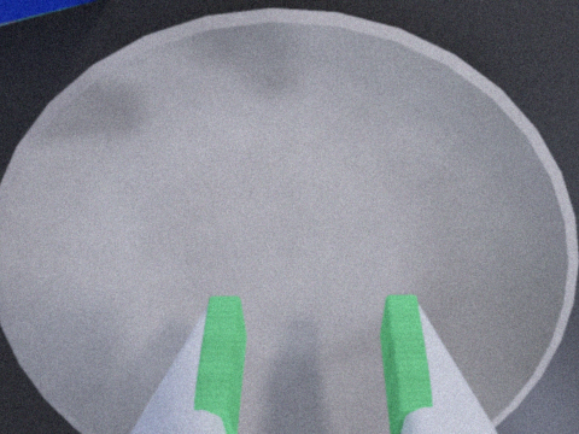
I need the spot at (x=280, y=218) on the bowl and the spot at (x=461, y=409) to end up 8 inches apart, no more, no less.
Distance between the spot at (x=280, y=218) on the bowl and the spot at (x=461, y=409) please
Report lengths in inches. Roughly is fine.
4 inches
